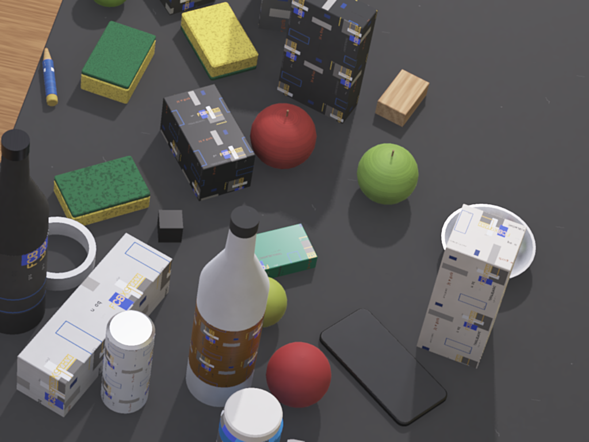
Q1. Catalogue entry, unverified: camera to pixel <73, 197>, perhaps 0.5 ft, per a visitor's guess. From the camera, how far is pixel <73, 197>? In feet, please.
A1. 7.9 ft

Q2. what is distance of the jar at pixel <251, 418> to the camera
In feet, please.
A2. 7 ft

